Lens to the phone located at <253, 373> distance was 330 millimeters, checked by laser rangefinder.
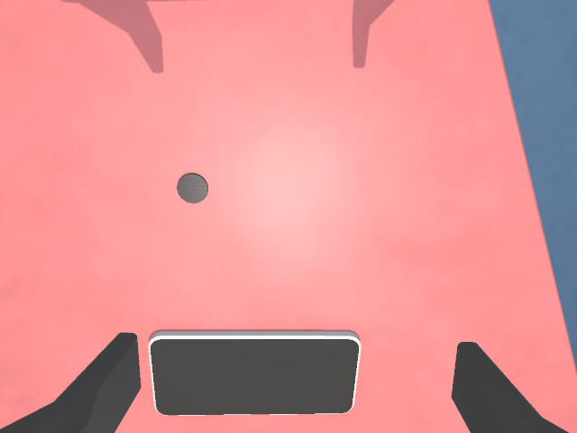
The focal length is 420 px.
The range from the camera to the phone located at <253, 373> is 330 millimeters.
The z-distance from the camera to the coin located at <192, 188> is 279 millimeters.
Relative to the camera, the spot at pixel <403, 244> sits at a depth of 304 millimeters.
